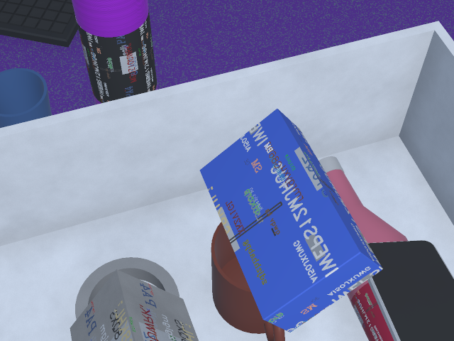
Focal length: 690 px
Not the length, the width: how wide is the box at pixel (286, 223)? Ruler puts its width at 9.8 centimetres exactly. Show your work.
Real size = 9.8 cm (as stated)
Answer: 9.8 cm
